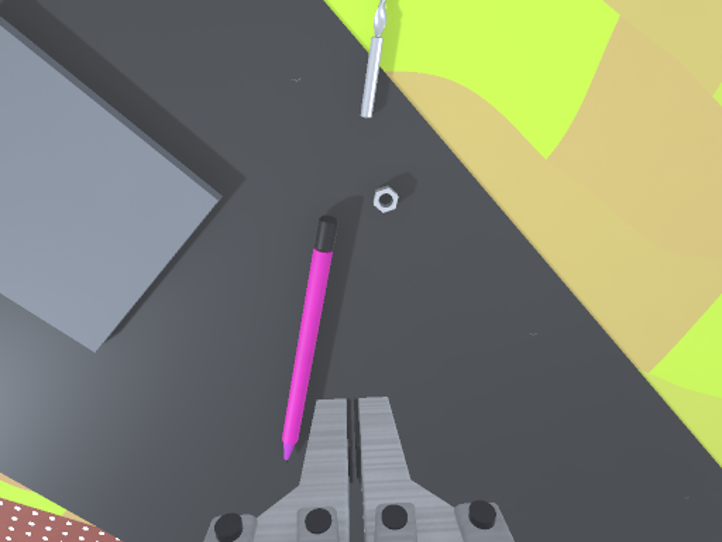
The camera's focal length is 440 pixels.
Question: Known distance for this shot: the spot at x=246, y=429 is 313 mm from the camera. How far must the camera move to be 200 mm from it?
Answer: That comes to 113 mm.

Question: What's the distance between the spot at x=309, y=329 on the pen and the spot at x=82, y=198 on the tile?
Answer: Straight line: 142 mm.

